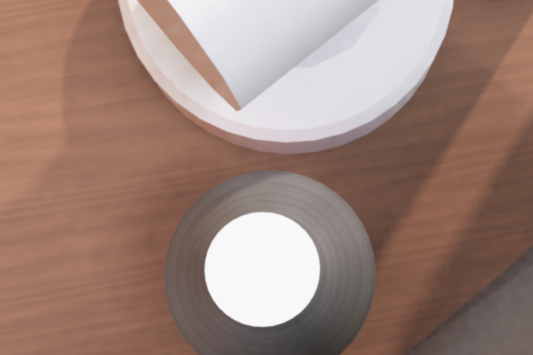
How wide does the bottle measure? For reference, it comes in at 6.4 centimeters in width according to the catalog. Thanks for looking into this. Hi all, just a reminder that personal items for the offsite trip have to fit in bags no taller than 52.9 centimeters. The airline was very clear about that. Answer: 6.4 centimeters.
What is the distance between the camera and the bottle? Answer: 24 centimeters.
